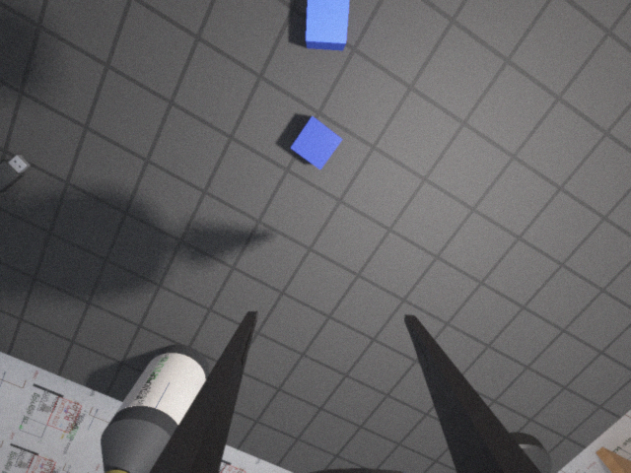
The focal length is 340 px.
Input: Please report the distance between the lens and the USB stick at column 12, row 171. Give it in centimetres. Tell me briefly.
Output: The camera is separated from the USB stick at column 12, row 171 by 31.6 centimeters.
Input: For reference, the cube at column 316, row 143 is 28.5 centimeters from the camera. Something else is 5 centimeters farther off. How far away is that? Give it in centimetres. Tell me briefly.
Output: That comes to 33.5 centimeters.
